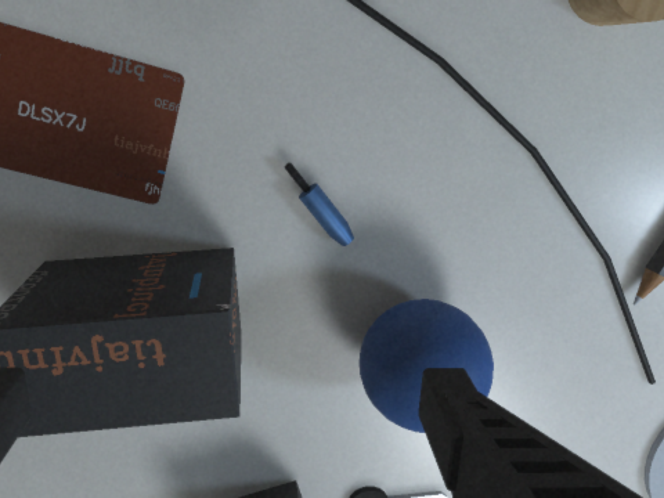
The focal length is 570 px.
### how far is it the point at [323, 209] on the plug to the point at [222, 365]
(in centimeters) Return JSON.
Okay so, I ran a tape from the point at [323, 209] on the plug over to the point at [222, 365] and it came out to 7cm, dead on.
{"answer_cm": 7}

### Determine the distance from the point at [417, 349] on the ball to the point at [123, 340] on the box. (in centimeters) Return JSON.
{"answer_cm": 9.5}

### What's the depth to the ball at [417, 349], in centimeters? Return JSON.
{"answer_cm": 19.5}

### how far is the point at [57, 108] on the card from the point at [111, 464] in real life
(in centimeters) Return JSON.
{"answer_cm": 14.9}

